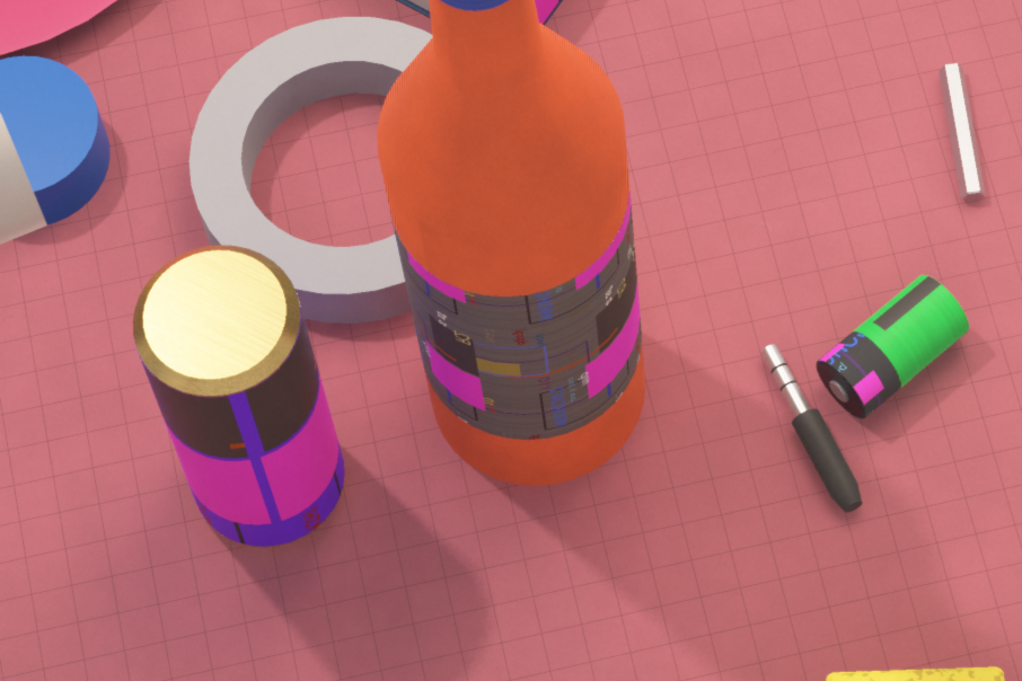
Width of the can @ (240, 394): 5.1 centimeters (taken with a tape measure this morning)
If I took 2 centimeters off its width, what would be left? It works out to 3.1 centimeters.
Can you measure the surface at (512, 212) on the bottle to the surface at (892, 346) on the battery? Straight line: 21 centimeters.
